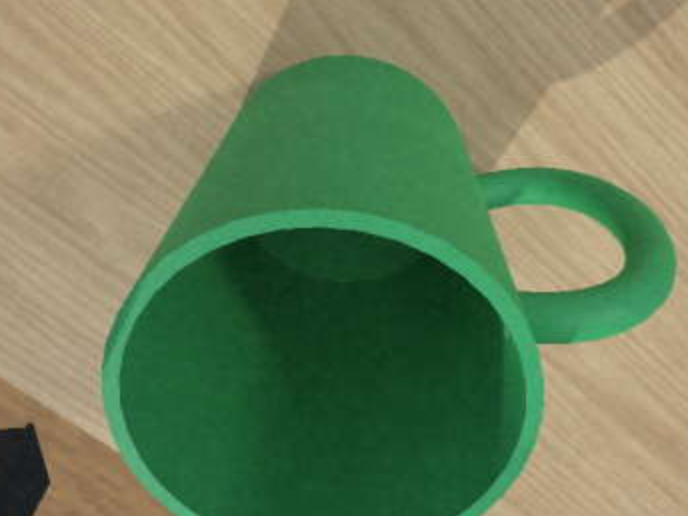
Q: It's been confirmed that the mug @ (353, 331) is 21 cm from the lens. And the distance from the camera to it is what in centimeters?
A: The camera is 21 cm from the mug @ (353, 331).
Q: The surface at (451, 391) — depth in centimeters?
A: It's 16.5 cm away.
